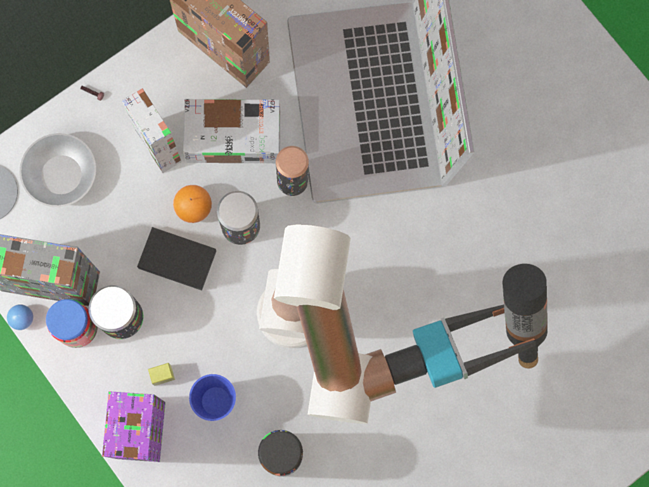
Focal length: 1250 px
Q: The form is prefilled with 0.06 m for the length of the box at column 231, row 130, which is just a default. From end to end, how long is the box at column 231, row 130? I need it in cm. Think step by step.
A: Distance ~ 208.3 cm
Edges: (184, 130), (279, 131)
Span in the image = sqrt((279 - 184)**2 + (131 - 130)**2) = 95 px
True span = distance * span in the image / focal length = 208.3 * 95 / 1250 = 15.8 cm
